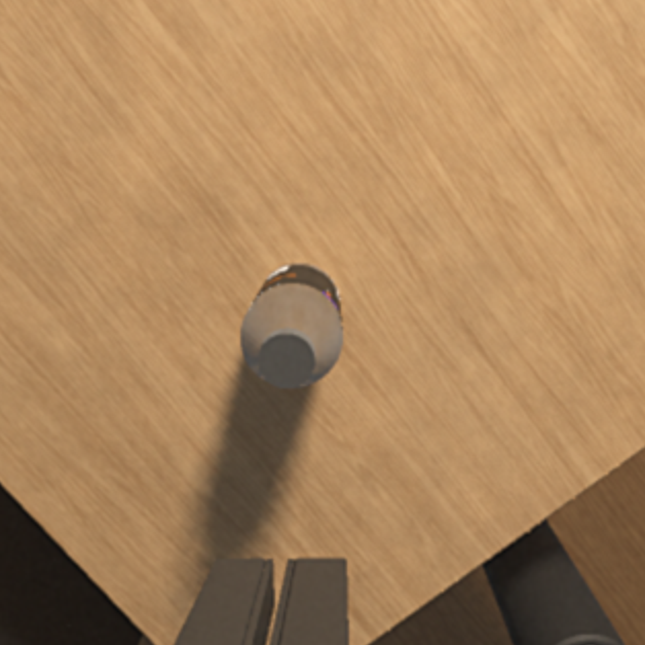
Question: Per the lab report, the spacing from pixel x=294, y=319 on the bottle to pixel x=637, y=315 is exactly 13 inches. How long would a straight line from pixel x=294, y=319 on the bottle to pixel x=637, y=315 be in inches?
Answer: The straight-line distance between pixel x=294, y=319 on the bottle and pixel x=637, y=315 is 13 inches.

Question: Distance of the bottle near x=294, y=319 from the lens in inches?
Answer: Measured from the camera, the bottle near x=294, y=319 is 17.6 inches away.

